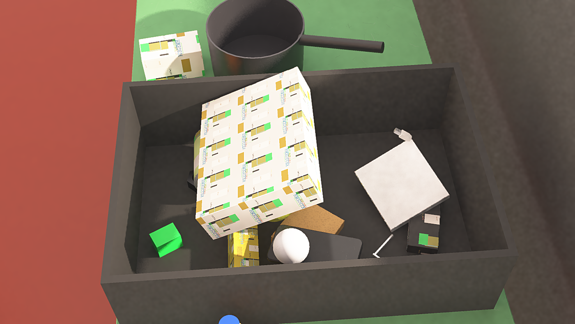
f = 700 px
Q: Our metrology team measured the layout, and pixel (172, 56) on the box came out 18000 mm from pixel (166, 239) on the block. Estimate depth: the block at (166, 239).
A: 1189 mm
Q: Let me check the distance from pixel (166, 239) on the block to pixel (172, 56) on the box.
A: 18000 mm can't be right. It looks like about 418 mm.
